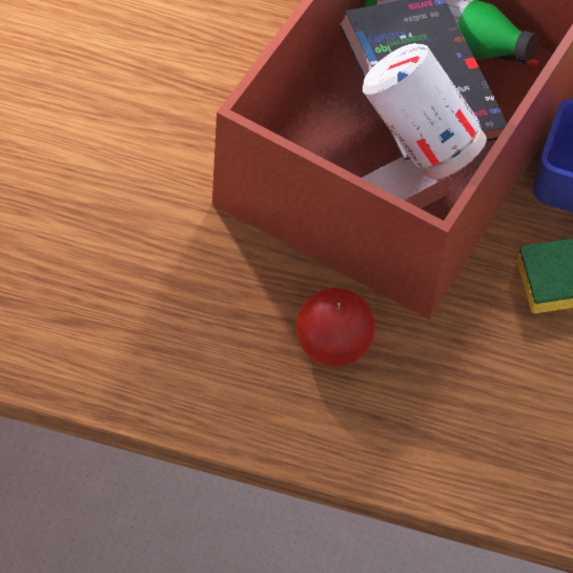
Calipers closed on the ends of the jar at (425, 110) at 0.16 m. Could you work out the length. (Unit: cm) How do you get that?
True span ≈ 16.0 cm (given)
No estimate is needed, so the answer is 16.0 cm.
